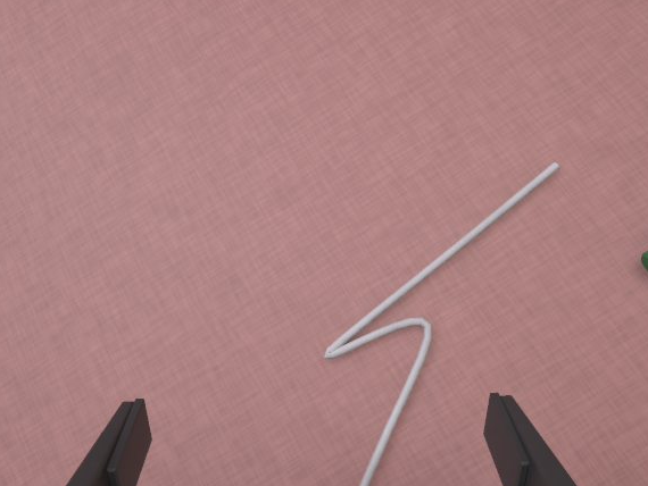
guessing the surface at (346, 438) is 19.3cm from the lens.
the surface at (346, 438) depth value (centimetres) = 21.2
